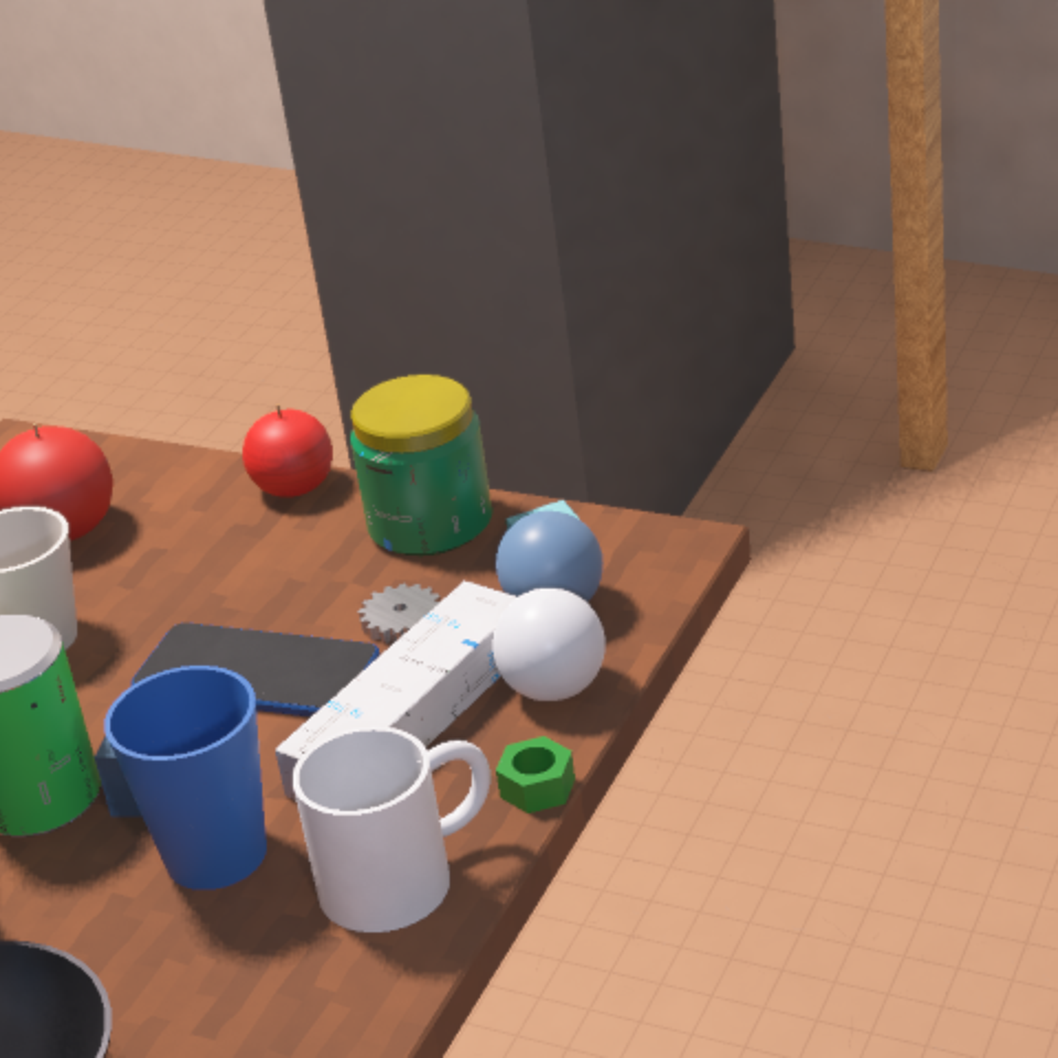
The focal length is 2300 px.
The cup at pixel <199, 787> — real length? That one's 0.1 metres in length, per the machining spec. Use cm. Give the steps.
Actual span: about 10.0 cm (as stated)
Answer: 10.0 cm
